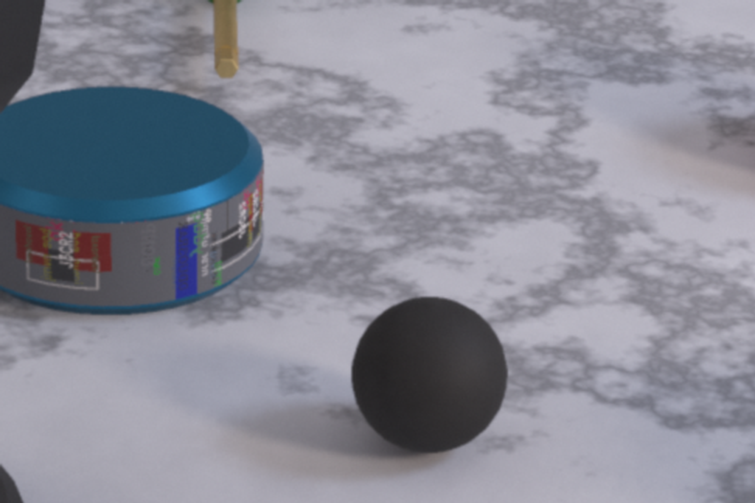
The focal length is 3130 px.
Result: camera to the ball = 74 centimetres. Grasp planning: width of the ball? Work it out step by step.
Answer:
Depth = 74.0 cm, as given
Edge pixels: (351, 374), (507, 374)
Apparent span = 507 - 351 = 156 px
Real span = depth · apparent span / focal length = 74.0 · 156 / 3130 = 3.7 cm
